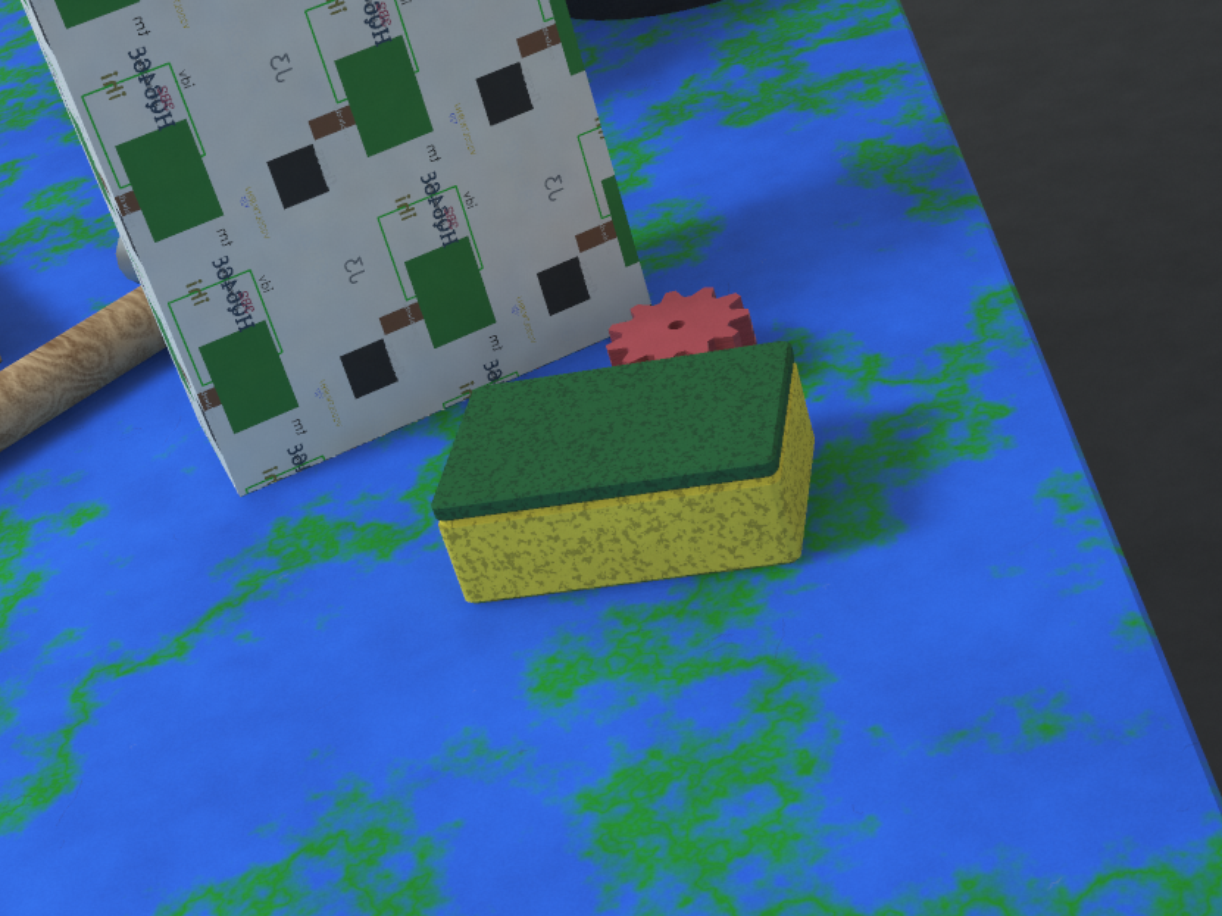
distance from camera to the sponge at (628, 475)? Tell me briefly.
Approximately 61.3 cm.
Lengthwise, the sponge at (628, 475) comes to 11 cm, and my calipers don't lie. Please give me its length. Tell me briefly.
It's 11 cm long.
